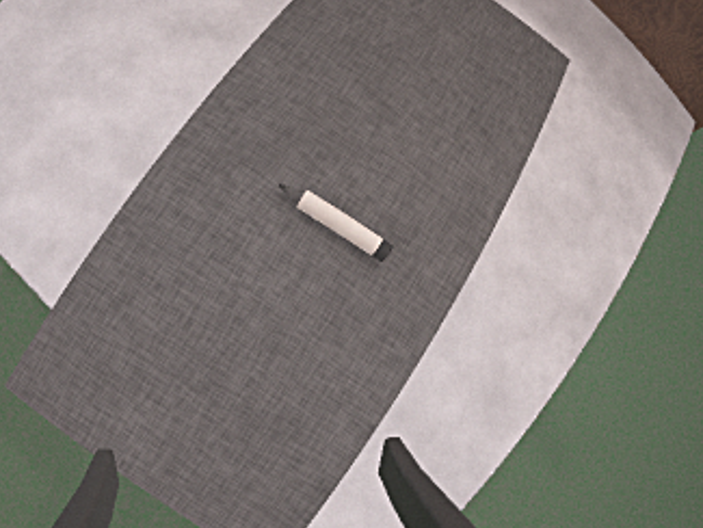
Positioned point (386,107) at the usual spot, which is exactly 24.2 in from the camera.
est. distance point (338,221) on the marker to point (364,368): 6.5 in
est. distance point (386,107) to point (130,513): 53.9 in
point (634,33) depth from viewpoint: 30.2 in
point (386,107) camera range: 24.2 in
